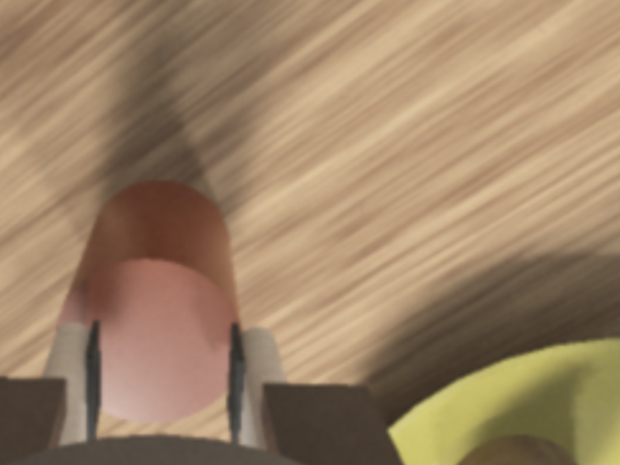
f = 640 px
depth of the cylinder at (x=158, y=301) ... 15 centimetres
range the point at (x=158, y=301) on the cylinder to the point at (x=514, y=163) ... 12.5 centimetres
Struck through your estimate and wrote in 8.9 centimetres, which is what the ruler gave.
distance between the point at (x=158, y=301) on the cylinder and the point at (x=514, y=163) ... 8.9 centimetres
